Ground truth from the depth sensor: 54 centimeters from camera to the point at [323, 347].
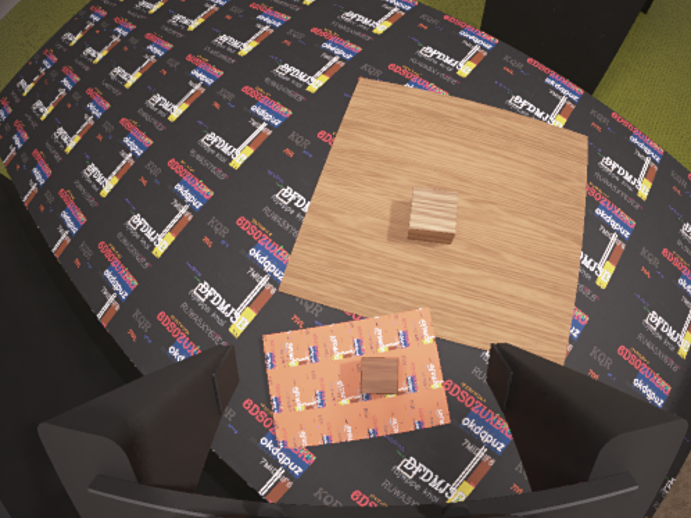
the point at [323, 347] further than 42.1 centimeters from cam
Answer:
Yes.
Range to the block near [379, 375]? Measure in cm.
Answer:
47.7 centimeters.
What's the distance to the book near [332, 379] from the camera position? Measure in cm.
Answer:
52.6 centimeters.
